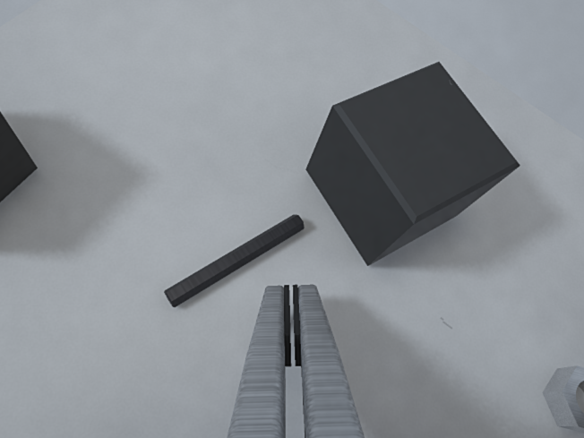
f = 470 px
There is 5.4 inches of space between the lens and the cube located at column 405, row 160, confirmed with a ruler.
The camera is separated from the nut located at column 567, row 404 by 6 inches.
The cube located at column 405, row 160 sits 5.4 inches from the camera.
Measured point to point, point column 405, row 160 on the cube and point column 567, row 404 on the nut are 3.8 inches apart.
